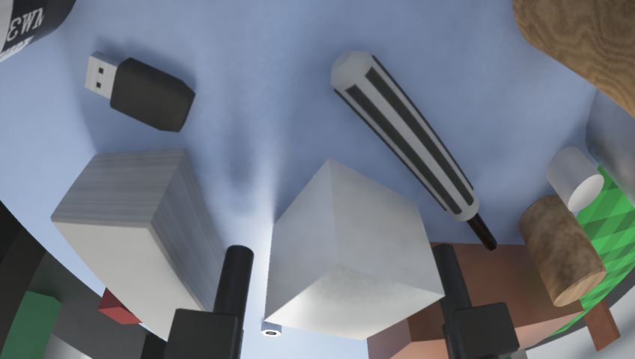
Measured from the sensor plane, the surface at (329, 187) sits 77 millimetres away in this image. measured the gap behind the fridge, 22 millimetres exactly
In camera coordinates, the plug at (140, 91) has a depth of 62 millimetres.
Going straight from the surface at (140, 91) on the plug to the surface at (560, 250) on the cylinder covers 140 millimetres.
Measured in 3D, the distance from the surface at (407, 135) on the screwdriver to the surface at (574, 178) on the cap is 66 millimetres.
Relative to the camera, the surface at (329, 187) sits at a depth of 77 millimetres.
